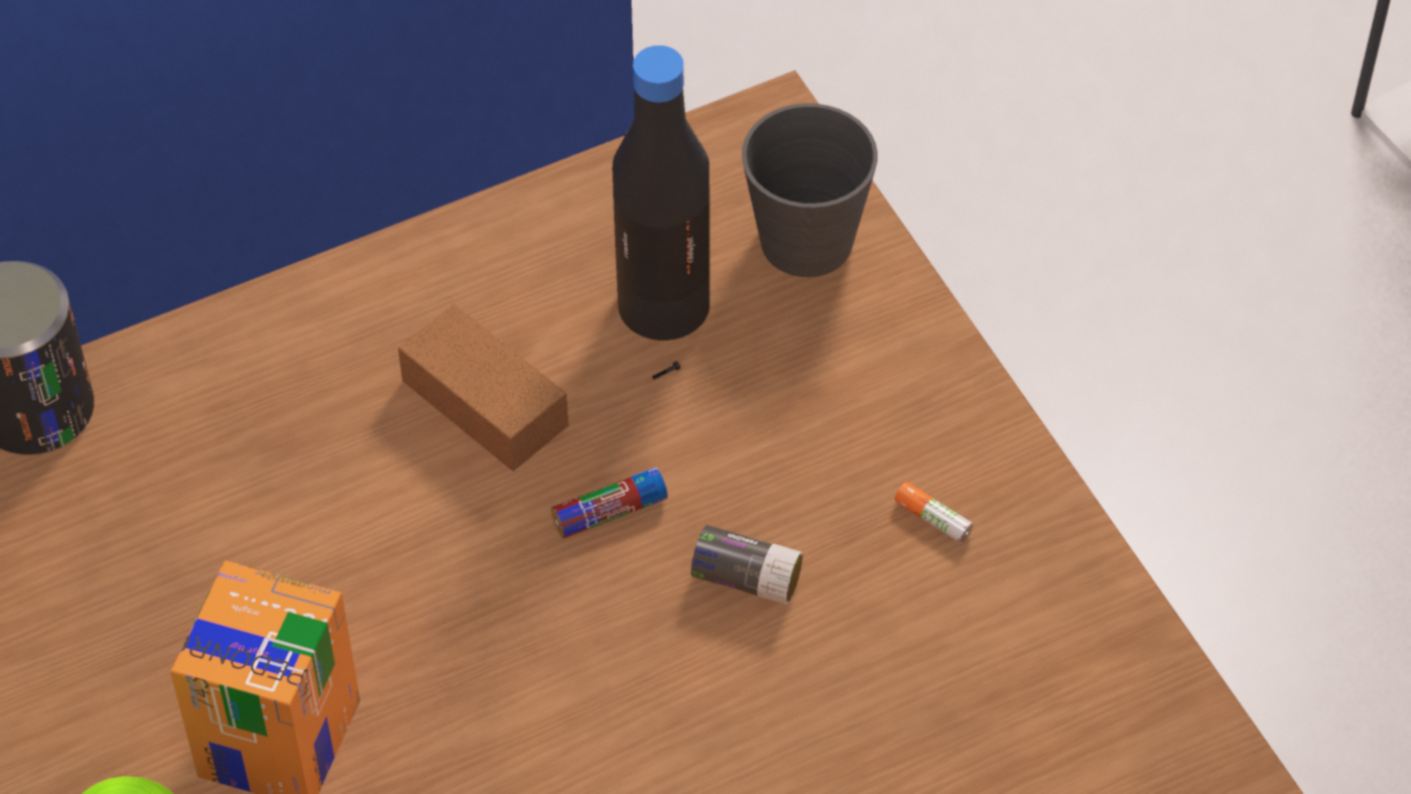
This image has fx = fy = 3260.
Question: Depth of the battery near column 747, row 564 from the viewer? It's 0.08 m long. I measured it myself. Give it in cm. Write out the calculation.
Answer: Actual span = 8.0 cm (given)
Endpoints: (694, 549), (797, 579)
Span in the image = sqrt((797 - 694)^2 + (579 - 549)^2) = 107 px
Distance = focal length * actual span / span in the image = 3260 * 8.0 / 107 = 243.7 cm
